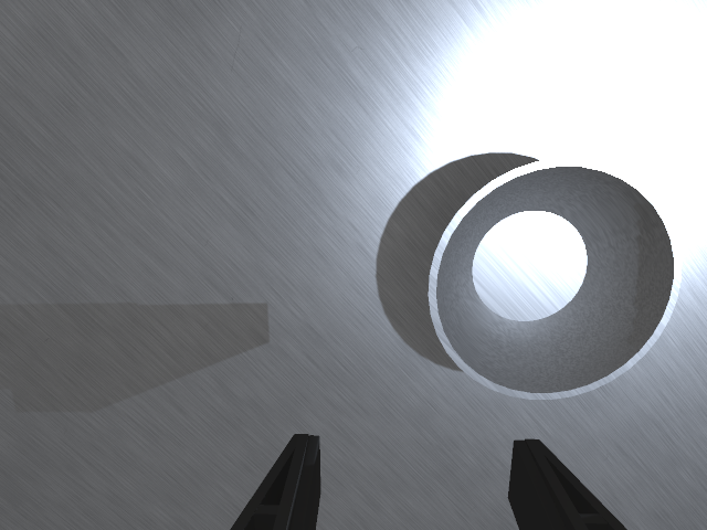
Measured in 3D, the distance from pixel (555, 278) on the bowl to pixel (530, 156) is 5.3 cm.
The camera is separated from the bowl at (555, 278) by 21.8 cm.
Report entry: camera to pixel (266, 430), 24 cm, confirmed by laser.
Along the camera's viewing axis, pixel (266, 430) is 24 cm out.
